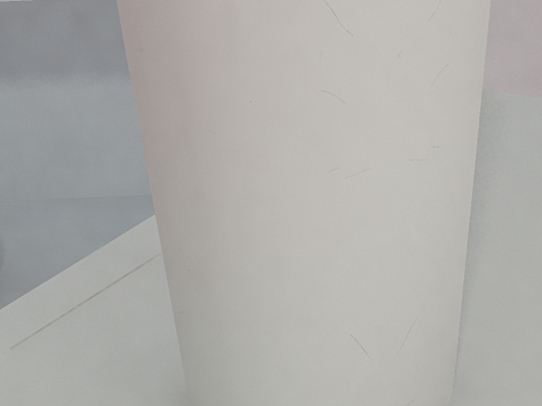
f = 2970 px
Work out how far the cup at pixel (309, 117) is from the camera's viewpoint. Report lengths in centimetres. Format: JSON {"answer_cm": 47.2}
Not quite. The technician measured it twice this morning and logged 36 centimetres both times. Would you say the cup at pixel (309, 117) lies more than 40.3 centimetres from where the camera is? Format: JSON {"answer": false}
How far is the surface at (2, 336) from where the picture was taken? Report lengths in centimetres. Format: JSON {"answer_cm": 41.9}
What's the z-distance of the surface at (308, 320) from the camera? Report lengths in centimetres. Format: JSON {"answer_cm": 37.4}
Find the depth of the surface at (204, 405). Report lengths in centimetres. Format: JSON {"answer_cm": 38.9}
